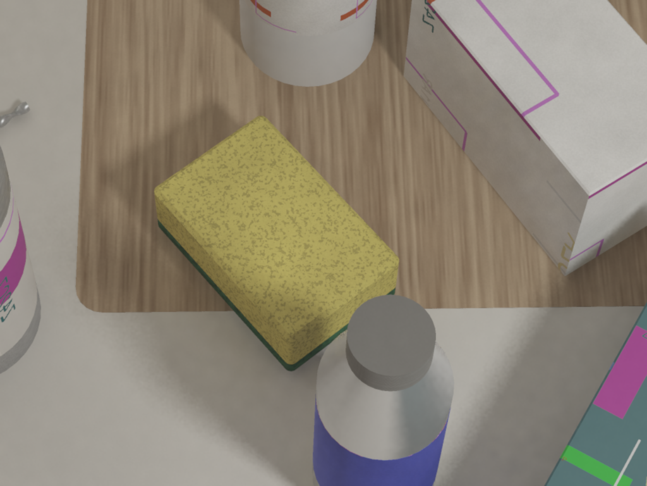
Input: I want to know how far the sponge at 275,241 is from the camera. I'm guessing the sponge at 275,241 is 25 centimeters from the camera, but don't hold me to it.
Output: approx. 76.1 centimeters
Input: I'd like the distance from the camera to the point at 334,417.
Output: approx. 66.1 centimeters
